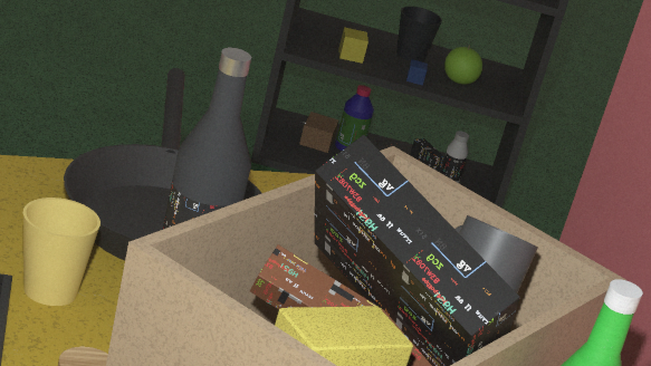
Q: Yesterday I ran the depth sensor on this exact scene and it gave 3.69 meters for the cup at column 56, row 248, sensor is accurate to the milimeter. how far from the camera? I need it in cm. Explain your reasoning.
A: Depth = 369.0 cm (given)
So the depth is 369.0 cm.
